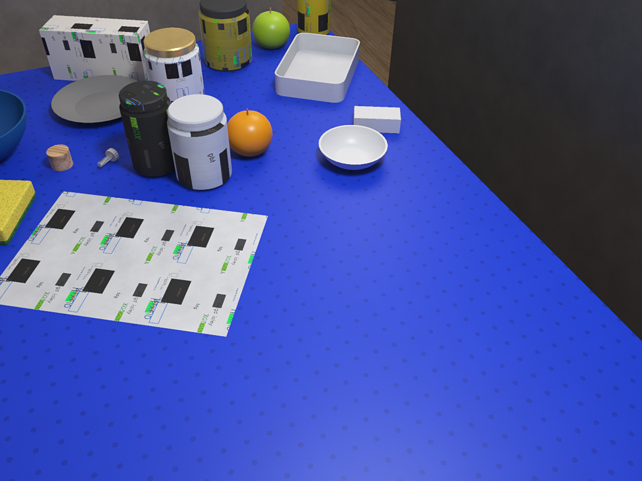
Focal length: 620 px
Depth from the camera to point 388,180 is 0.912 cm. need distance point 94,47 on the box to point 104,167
approximately 0.264 meters
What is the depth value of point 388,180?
About 0.912 meters, going by the photo. Is 0.912 cm a typo?
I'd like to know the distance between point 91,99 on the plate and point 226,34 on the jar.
approximately 0.256 meters
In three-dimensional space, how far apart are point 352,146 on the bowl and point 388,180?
approximately 0.093 meters
